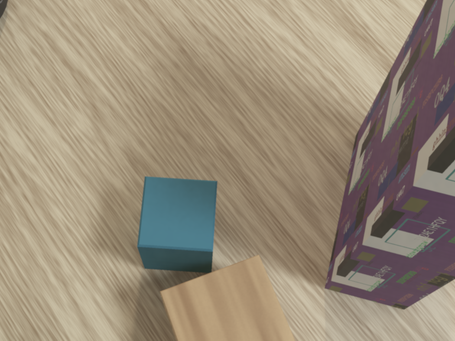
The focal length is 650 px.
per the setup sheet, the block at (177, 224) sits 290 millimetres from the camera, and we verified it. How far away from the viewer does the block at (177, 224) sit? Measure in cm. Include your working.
Depth: about 29.0 cm, as given
Answer: 29.0 cm
